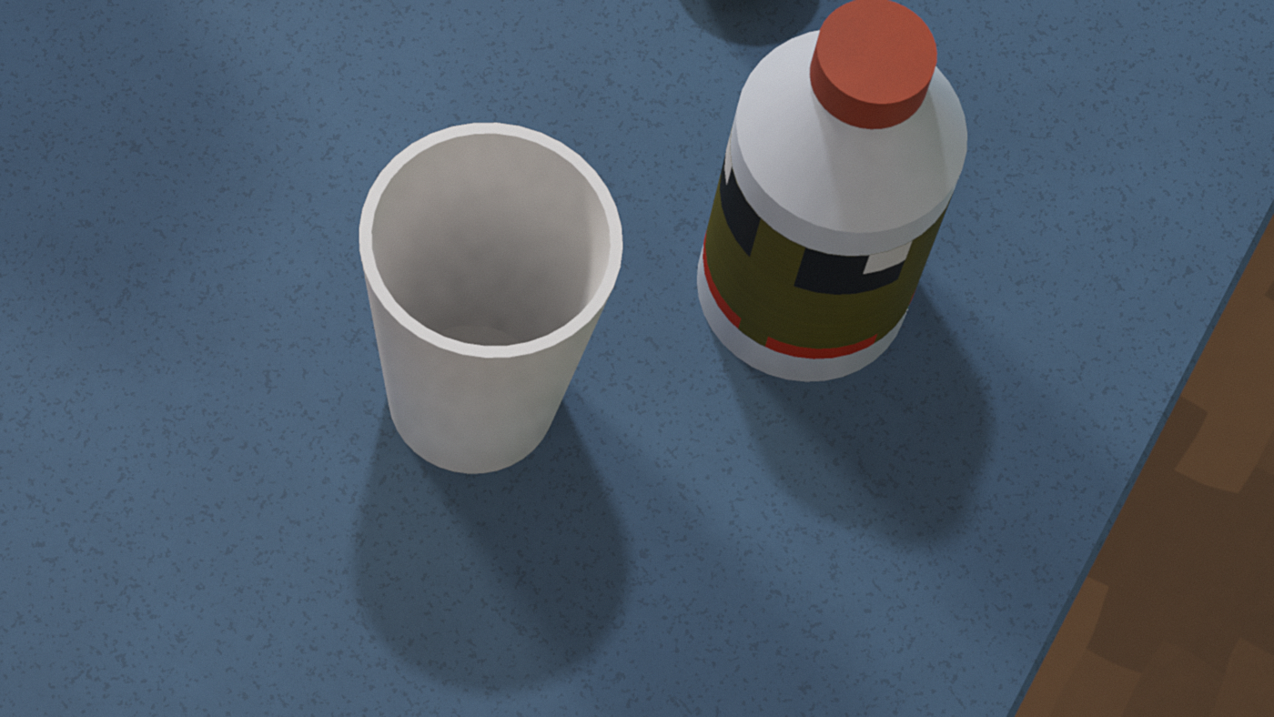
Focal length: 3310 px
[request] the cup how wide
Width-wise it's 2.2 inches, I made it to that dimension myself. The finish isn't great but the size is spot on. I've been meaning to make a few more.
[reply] 2.2 inches
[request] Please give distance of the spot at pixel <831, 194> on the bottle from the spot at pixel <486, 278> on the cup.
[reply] roughly 3.9 inches
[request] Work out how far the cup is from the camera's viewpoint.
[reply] roughly 31.5 inches
